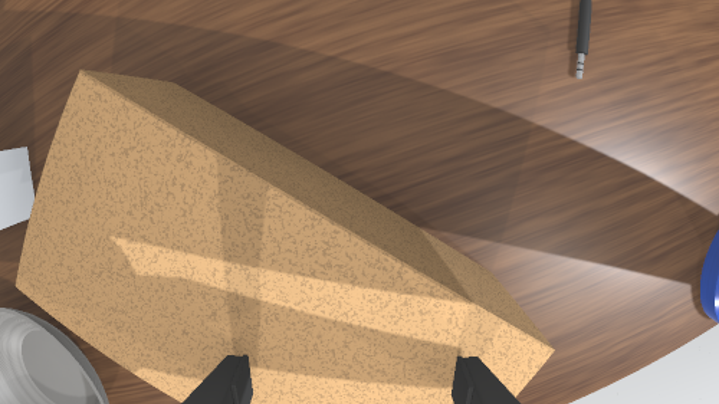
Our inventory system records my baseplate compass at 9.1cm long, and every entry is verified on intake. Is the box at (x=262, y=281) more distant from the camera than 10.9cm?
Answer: yes
